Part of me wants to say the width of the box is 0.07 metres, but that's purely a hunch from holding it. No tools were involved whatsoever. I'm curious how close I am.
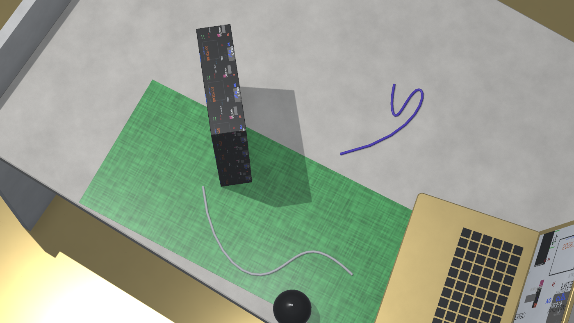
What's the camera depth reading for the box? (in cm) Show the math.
Actual size ≈ 5.7 cm
Edge pixels: (207, 108), (242, 103)
Size in the image = √((242 - 207)² + (108 - 103)²) = 35 px
Focal length ≈ 1400 px
Depth = focal length · actual size / size in the image = 1400 · 5.7 / 35 = 228.0 cm
